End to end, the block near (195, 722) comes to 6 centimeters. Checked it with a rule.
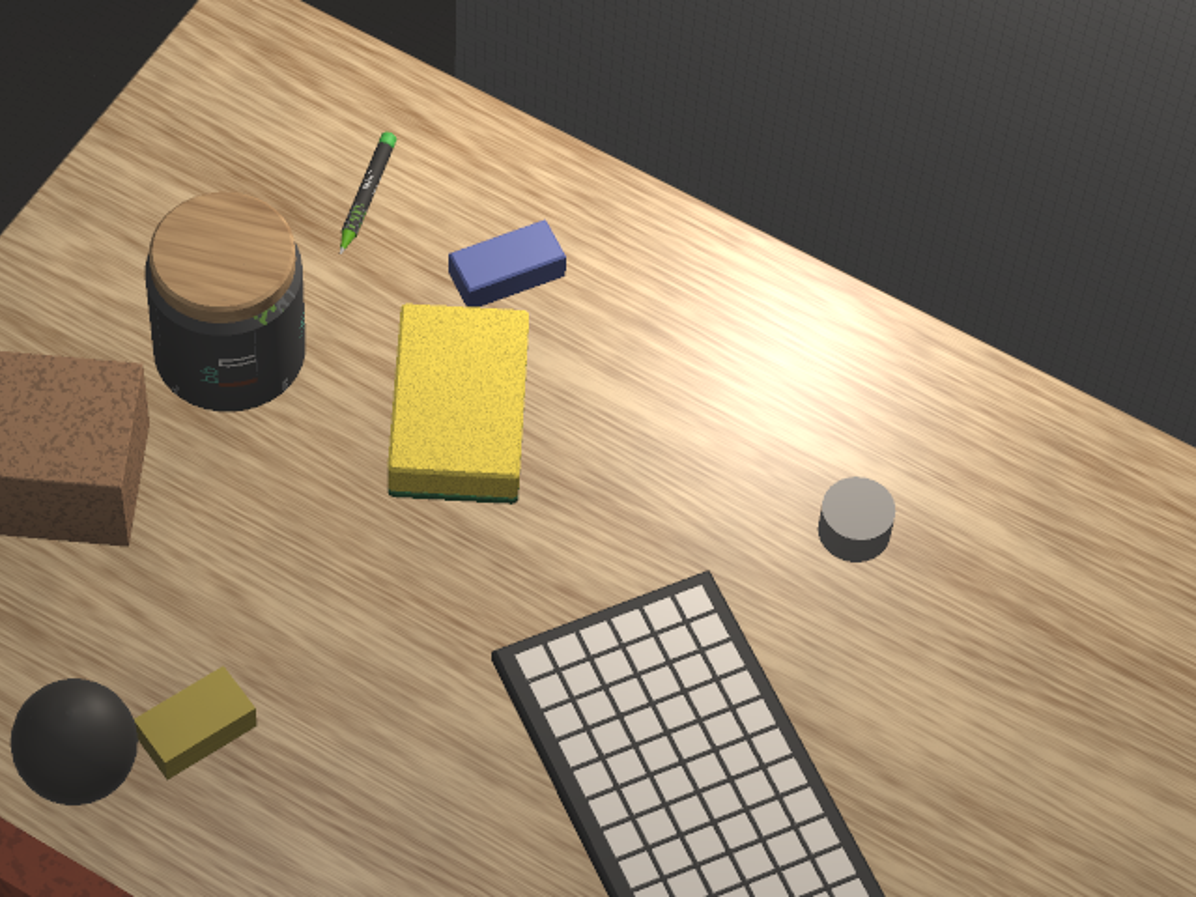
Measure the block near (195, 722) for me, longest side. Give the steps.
True size = 6.0 cm (as stated)
No estimate is needed, so the answer is 6.0 cm.
